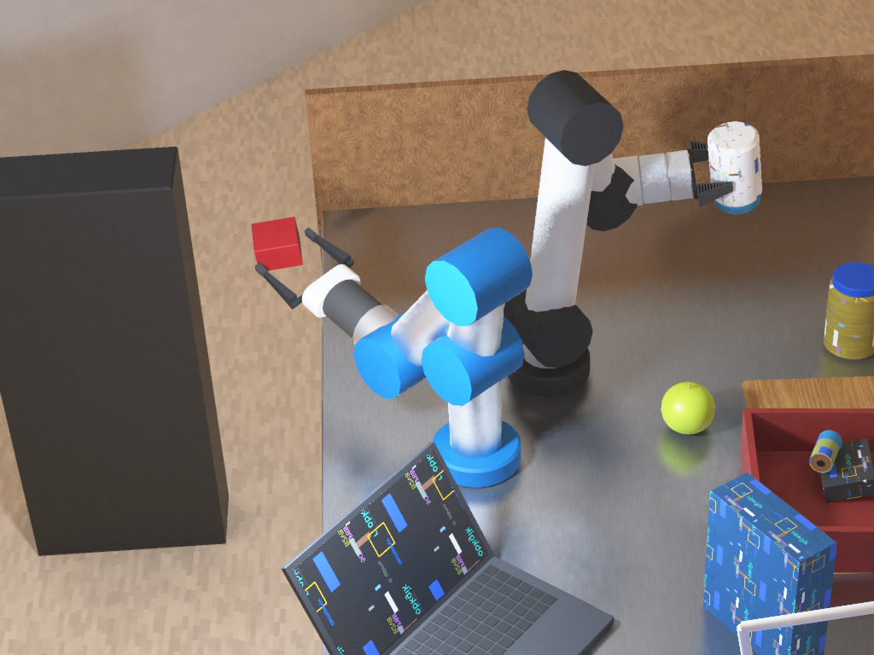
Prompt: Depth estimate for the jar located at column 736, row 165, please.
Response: 8.9 feet

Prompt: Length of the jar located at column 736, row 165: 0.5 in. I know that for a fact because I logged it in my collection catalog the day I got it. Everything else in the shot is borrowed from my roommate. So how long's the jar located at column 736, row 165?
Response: I think there's been a mix-up: it looks like 0.5 feet, not 0.5 in.

